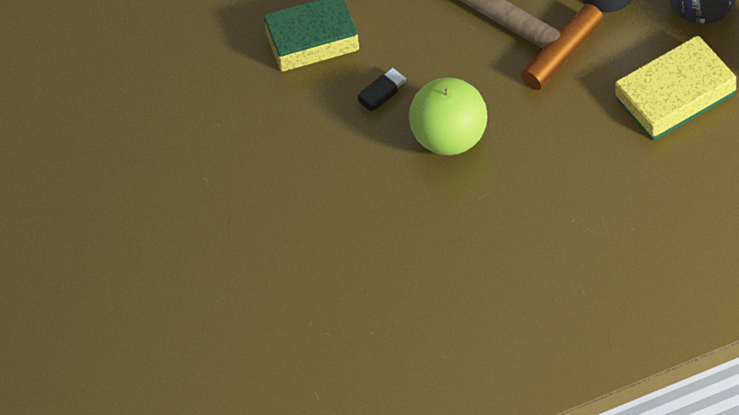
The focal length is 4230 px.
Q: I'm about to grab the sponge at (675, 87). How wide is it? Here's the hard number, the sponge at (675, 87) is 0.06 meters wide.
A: 0.06 meters
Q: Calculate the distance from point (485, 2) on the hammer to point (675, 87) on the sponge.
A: 0.19 meters
